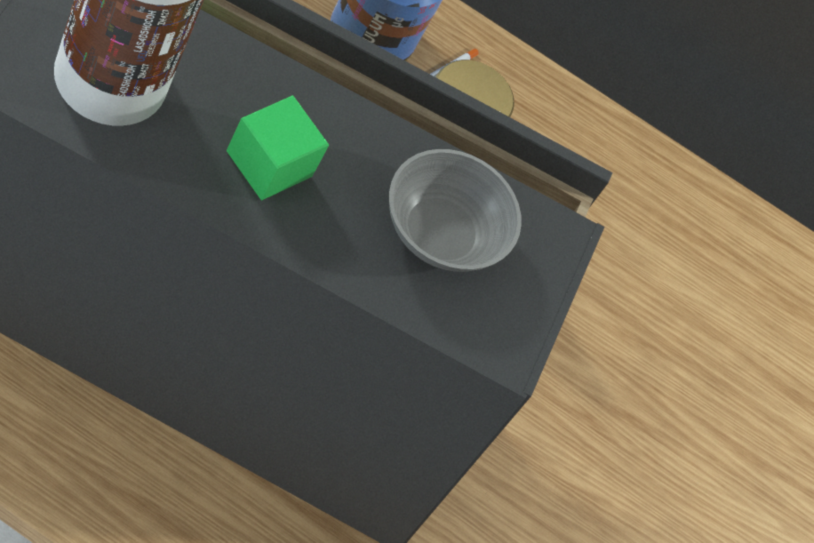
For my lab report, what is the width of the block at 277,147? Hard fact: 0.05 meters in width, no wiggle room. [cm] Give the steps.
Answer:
Real size = 5.0 cm, as given
So the width is 5.0 cm.
